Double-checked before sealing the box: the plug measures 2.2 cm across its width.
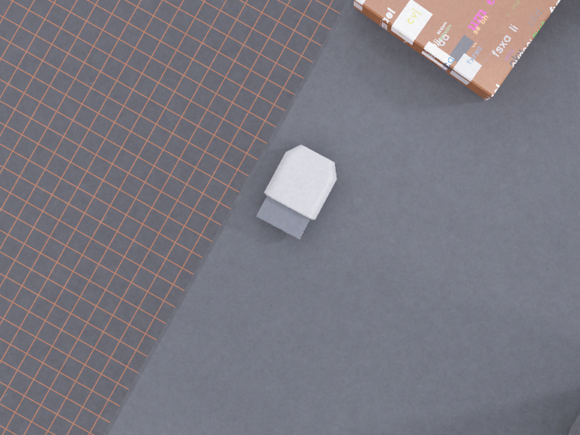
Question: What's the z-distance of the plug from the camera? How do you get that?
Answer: Physical span = 2.2 cm (given)
Endpoints: (272, 177), (323, 204)
Apparent span = √((323 − 272)² + (204 − 177)²) = 58 px
Focal length ≈ 1230 px
Distance from the camera = focal length × physical span / apparent span = 1230 × 2.2 / 58 = 46.7 cm
